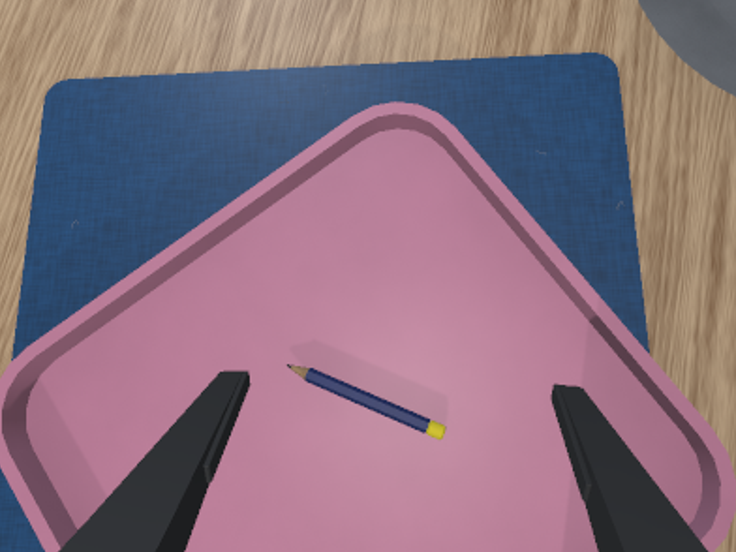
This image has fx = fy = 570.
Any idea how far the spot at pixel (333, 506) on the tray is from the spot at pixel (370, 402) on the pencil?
They're about 2.1 inches apart.

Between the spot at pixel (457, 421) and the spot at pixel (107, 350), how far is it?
approx 7.3 inches

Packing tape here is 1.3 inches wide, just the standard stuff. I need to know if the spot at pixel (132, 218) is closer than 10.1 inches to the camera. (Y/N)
N

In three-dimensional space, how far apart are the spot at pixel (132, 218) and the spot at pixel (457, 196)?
I'd say 7.1 inches.

